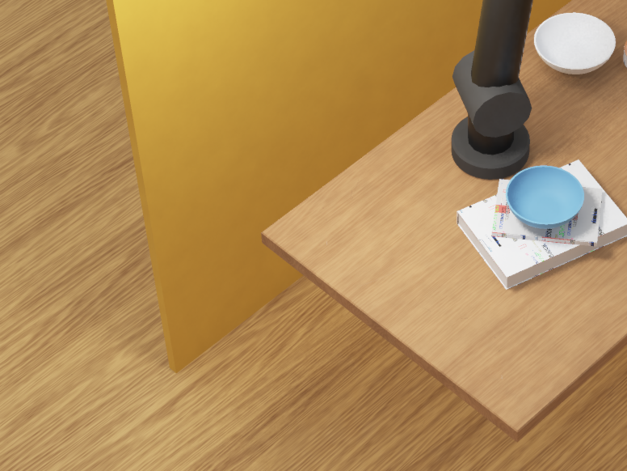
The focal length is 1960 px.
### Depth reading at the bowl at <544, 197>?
3.21 m

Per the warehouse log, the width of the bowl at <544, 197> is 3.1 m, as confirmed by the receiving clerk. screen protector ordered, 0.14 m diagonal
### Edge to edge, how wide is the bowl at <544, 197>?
I think there's been a mix-up: it looks like 0.13 m, not 3.1 m.

